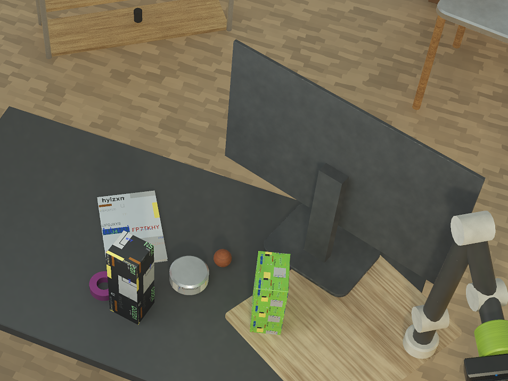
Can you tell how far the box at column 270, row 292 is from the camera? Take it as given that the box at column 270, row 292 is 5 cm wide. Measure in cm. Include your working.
Real size ≈ 5.0 cm (from the question)
Endpoints: (253, 291), (288, 294)
Apparent size = √((288 − 253)² + (294 − 291)²) = 35 px
Focal length ≈ 1010 px
Depth = focal length × real size ÷ apparent size = 1010 × 5.0 ÷ 35 = 144.3 cm
